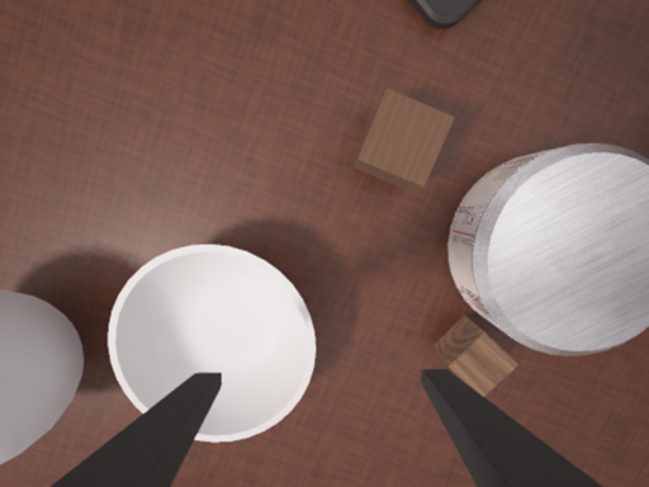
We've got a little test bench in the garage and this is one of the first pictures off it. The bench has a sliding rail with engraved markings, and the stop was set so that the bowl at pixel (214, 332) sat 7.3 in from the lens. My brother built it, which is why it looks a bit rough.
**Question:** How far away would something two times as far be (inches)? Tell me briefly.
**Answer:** That comes to 14.6 in.

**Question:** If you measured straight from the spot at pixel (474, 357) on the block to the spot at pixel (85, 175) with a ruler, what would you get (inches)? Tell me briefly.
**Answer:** I get 9 in.

